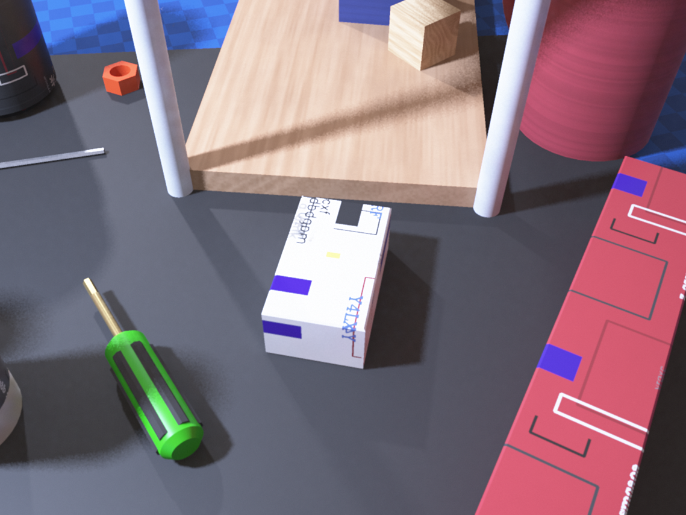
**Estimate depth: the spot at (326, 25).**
45.3 centimeters, roughly.

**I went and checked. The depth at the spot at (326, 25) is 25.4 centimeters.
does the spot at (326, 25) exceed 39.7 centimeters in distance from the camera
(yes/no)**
No.

